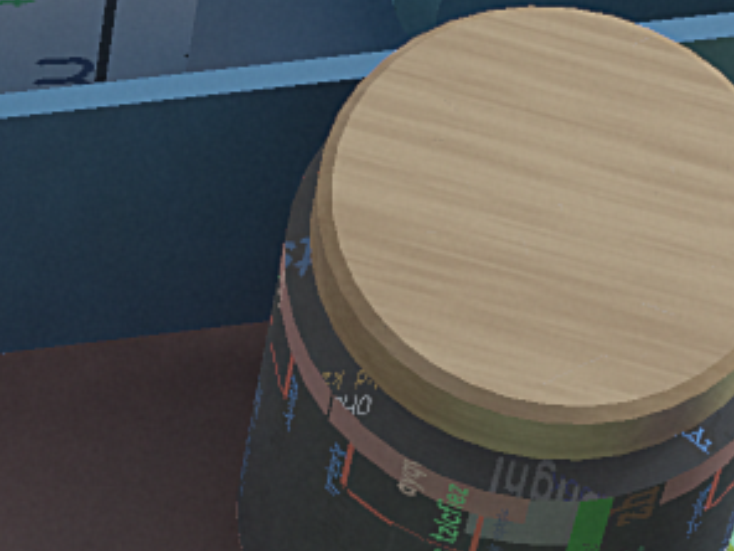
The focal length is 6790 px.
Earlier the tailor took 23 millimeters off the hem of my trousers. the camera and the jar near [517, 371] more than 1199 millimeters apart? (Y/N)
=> N
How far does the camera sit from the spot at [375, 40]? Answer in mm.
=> 1162
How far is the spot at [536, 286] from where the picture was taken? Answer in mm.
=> 1020
